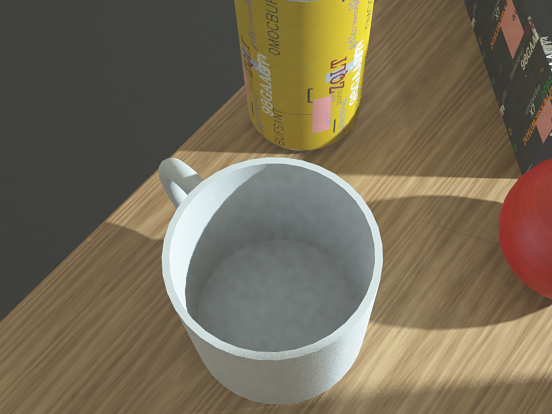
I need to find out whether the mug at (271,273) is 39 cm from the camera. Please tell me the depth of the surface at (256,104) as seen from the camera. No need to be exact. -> Around 35 cm.
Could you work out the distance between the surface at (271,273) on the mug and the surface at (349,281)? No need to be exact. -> They're about 4 cm apart.
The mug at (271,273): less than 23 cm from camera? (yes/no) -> No
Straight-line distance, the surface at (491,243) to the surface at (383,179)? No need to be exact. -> The distance is about 7 cm.
